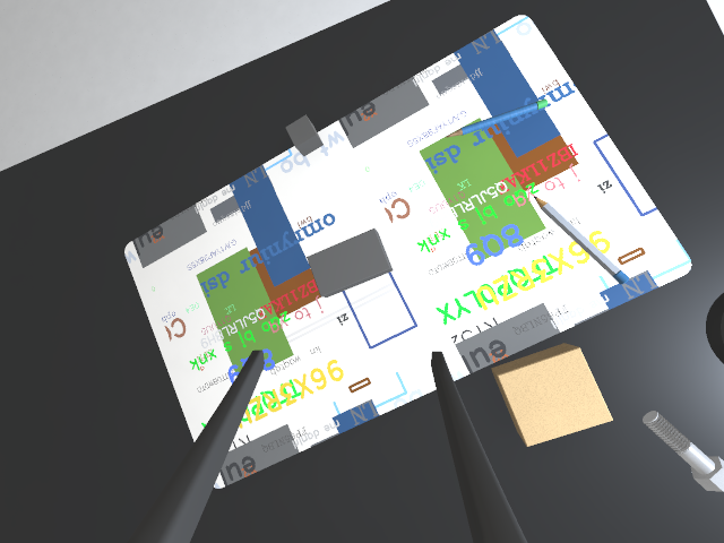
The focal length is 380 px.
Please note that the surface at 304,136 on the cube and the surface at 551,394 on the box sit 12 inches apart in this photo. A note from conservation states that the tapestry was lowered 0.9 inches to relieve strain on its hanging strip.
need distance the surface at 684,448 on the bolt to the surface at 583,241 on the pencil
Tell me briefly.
Straight line: 6.7 inches.
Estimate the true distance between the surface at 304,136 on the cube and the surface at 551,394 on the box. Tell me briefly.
The stated value is 12 inches.
